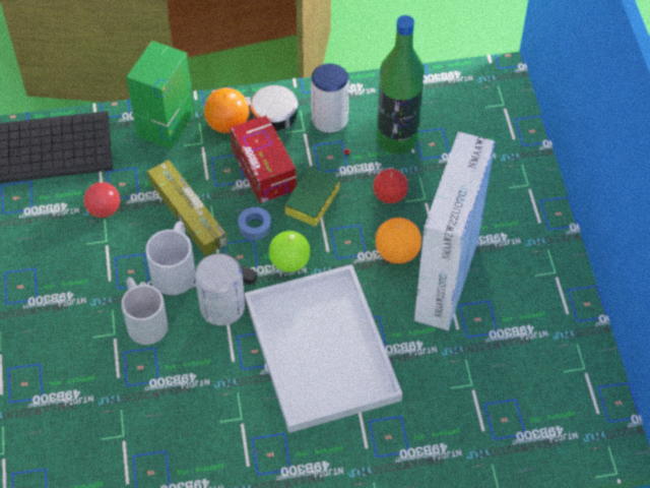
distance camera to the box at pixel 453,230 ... 1.99m
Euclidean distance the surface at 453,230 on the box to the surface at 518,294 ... 0.31m
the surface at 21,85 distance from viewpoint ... 3.51m
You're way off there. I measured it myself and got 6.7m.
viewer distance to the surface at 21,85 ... 6.7m
